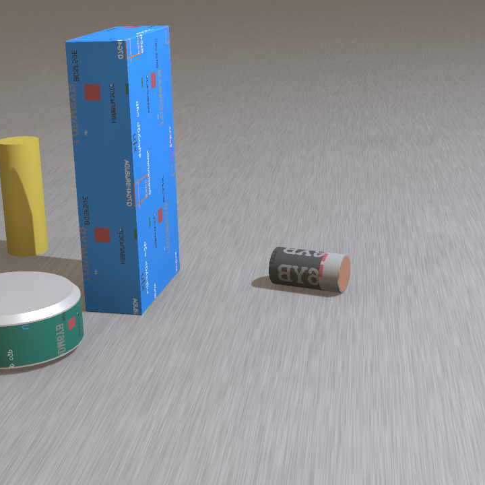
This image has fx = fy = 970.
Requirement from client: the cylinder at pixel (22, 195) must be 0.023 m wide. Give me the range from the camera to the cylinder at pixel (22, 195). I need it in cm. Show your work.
Real span ≈ 3.2 cm
Endpoints: (2, 198), (43, 194)
Span in the image = √((43 - 2)² + (198 - 194)²) = 41 px
Distance = focal length · real span / span in the image = 970 · 3.2 / 41 = 75.7 cm
